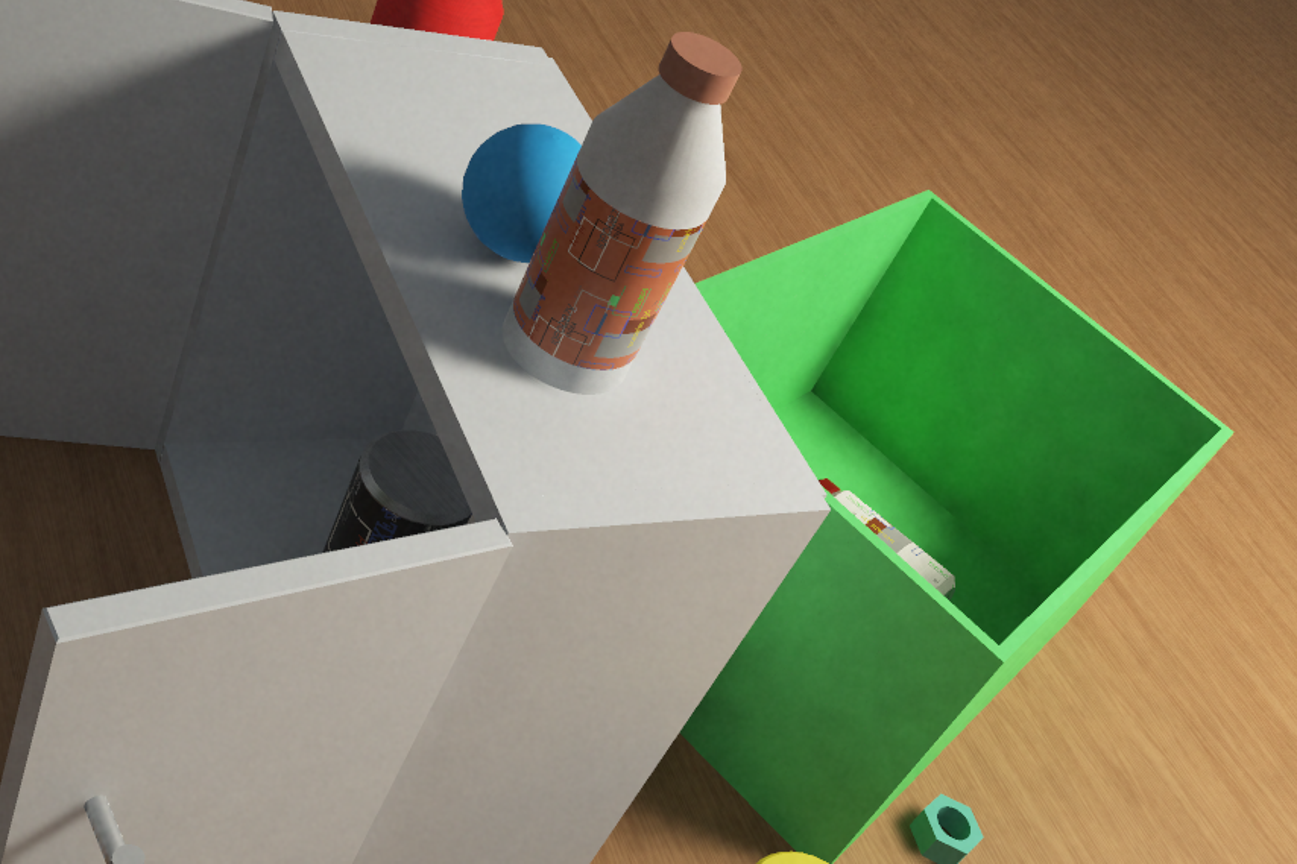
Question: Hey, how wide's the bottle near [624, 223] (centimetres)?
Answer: 5.7 cm

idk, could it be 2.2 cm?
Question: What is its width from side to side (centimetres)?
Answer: 5.7 cm

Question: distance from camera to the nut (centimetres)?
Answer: 99.5 cm

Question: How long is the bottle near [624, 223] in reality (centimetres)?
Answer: 16.3 cm

